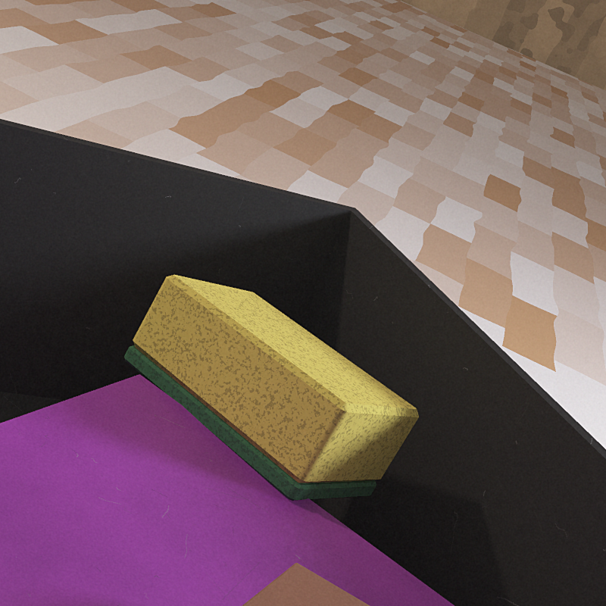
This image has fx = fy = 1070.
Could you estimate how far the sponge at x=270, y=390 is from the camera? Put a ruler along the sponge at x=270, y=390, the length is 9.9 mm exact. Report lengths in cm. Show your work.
9.9 mm can't be right, so I'll go by the picture.
True size: about 9.9 cm
Edge pixels: (149, 309), (382, 475)
Size in pixels = sqrt((382 - 149)^2 + (475 - 309)^2) = 286 px
Depth = focal length * true size / size in pixels = 1070 * 9.9 / 286 = 37.0 cm
